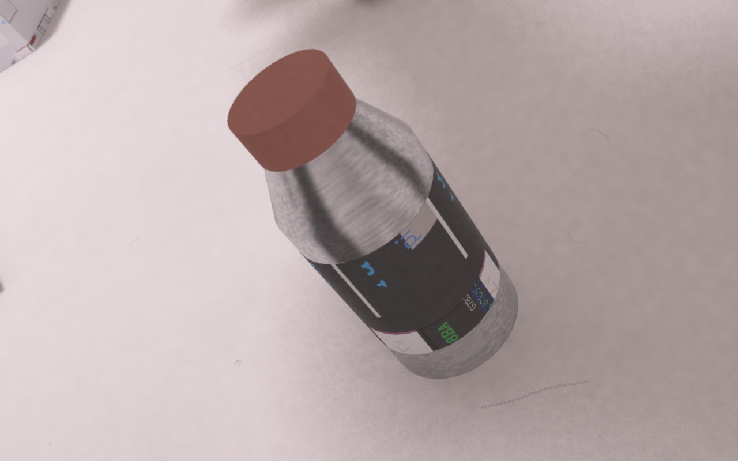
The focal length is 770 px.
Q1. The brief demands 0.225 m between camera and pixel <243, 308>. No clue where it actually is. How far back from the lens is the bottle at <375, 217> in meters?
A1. 0.192 m or so.

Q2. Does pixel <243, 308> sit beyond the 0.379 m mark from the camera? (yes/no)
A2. No

